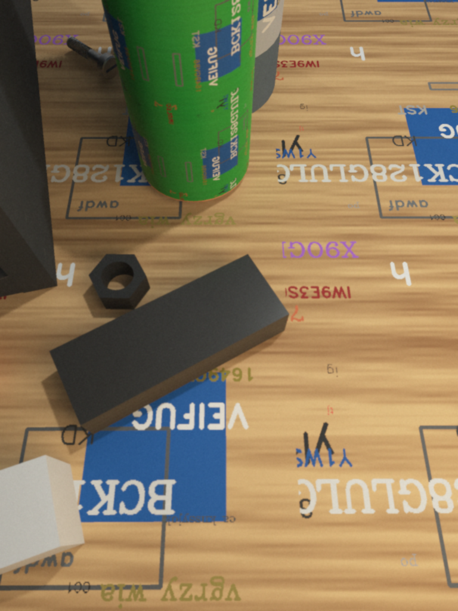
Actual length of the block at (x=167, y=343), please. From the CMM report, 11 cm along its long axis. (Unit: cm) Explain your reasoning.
Actual size ≈ 11.0 cm, as given
Answer: 11.0 cm
